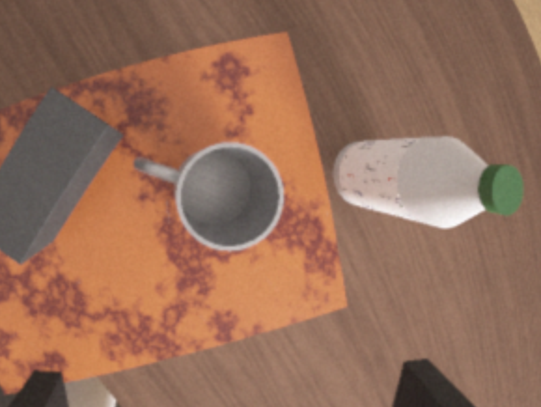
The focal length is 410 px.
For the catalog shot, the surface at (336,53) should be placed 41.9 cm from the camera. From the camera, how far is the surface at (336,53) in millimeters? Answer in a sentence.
The surface at (336,53) sits about 398mm away.
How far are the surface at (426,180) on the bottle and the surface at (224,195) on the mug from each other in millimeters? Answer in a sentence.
My estimate is 188mm.
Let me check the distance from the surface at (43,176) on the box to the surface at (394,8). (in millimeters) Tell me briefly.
roughly 392mm
